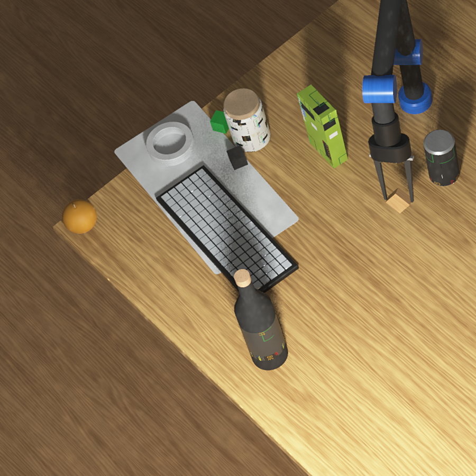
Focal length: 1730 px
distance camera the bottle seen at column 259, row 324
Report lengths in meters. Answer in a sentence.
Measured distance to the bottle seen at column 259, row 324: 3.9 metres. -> The camera is separated from the bottle seen at column 259, row 324 by 3.9 metres.
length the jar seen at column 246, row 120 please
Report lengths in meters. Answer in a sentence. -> The true length of the jar seen at column 246, row 120, not its pixel size, is 0.17 metres.
